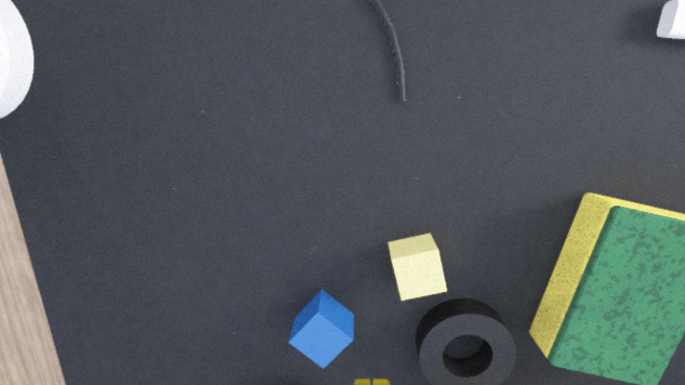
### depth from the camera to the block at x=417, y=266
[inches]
9

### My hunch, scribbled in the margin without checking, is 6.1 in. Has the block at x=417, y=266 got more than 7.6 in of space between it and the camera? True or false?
true

